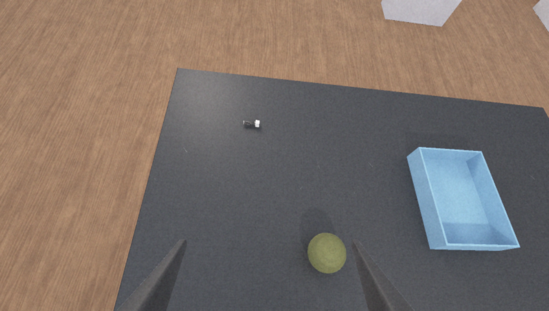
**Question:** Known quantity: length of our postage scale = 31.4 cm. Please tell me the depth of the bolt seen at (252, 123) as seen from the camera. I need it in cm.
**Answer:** 50.8 cm.

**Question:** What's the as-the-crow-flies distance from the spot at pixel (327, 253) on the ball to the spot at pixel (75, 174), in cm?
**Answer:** 117 cm.

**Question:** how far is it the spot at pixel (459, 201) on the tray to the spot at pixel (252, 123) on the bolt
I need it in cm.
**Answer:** 41.3 cm.

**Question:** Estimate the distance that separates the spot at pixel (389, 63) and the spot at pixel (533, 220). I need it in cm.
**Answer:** 138.3 cm.

